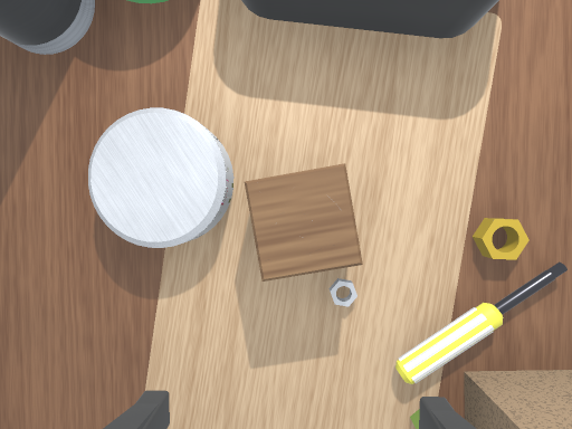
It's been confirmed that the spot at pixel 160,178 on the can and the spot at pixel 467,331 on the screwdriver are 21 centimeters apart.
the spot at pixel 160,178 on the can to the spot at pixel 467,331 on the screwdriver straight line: 21 centimeters
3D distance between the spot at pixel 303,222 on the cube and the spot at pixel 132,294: 13.9 centimeters
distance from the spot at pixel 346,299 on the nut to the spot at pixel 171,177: 13.5 centimeters
